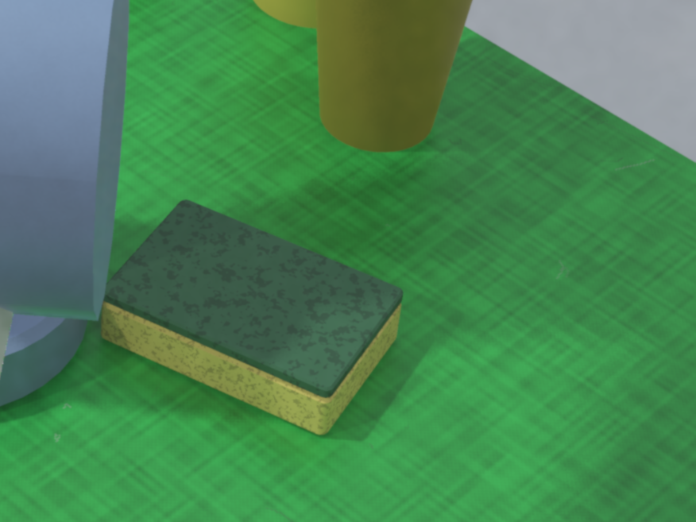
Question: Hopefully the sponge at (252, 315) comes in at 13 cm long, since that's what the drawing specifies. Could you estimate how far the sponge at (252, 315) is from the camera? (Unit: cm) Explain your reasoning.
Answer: Physical size ≈ 10.8 cm
Edges: (128, 258), (373, 367)
Size in pixels = √((373 − 128)² + (367 − 258)²) = 268 px
Focal length ≈ 2170 px
Distance = focal length × physical size ÷ size in pixels = 2170 × 10.8 ÷ 268 = 87.4 cm
